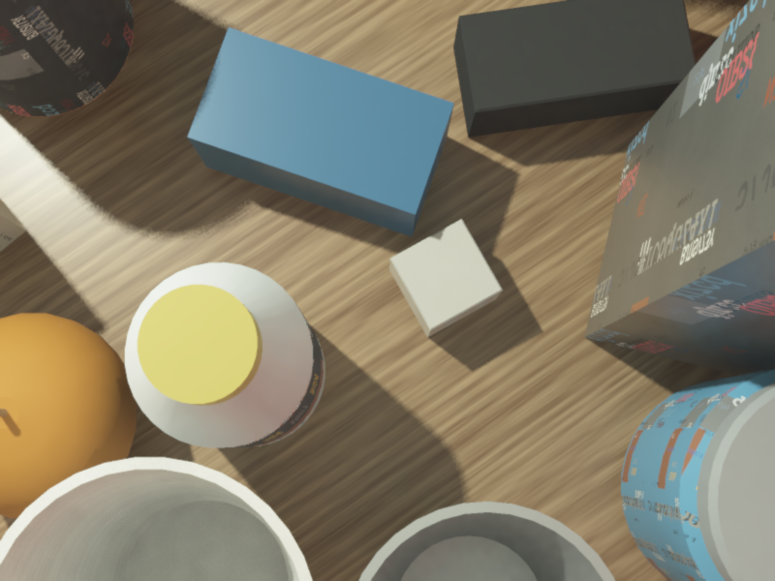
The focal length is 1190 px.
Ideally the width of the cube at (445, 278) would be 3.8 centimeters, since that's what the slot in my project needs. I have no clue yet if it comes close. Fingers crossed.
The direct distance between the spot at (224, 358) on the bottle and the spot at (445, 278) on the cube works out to 11.7 centimeters.
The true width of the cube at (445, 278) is 2.9 centimeters.
